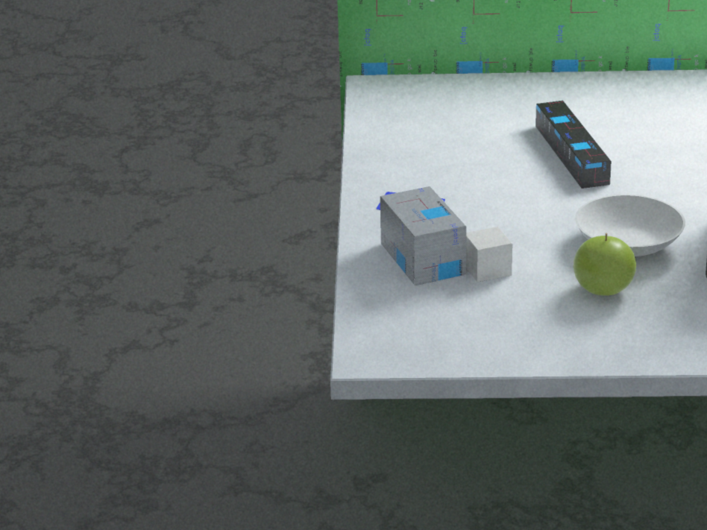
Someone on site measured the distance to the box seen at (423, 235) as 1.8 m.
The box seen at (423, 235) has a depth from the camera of 1.8 m.
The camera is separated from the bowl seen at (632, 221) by 1.92 m.
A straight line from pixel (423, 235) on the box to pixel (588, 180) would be 0.29 m long.
